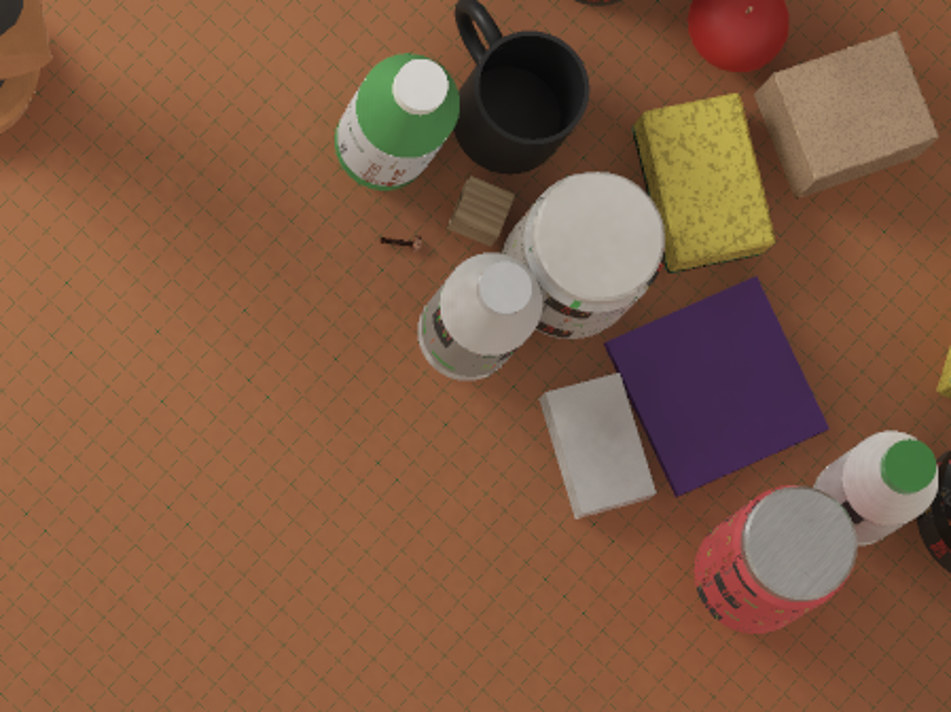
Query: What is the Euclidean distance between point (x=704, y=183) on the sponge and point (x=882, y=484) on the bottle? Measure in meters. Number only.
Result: 0.23
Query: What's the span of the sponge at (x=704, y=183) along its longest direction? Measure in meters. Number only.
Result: 0.1
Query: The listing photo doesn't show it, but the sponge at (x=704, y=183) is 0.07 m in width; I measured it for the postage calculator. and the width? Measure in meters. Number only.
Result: 0.07
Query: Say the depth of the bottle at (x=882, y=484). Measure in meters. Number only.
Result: 3.57
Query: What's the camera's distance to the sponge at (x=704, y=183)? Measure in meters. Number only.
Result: 3.7
